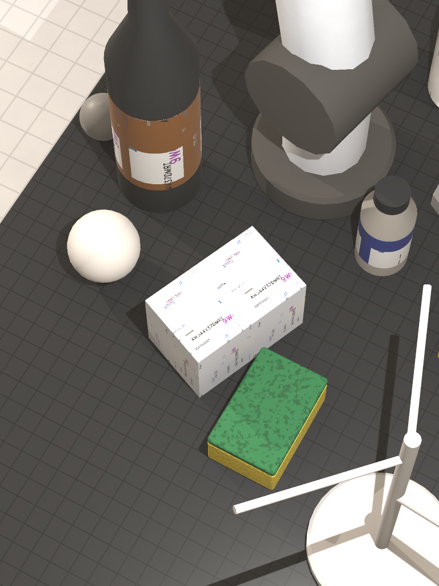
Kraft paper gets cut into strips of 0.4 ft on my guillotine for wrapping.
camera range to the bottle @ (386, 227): 4.2 ft
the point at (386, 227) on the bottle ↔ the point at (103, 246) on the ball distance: 0.8 ft
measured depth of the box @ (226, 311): 4.1 ft
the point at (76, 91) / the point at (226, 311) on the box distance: 3.7 ft
